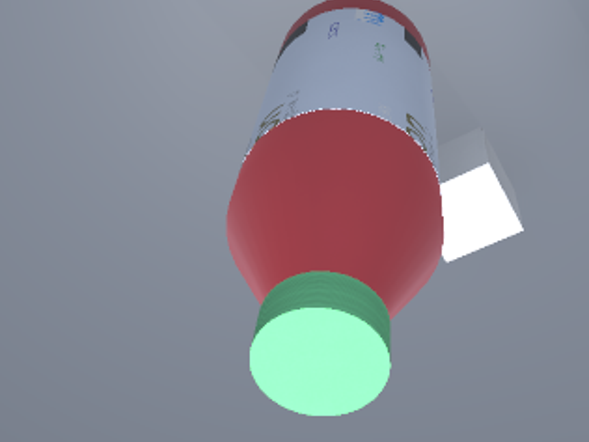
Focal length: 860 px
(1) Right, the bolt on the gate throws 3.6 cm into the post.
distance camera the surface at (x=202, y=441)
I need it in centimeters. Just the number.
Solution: 43.6
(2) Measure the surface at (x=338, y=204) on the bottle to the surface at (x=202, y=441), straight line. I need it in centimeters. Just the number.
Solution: 26.9
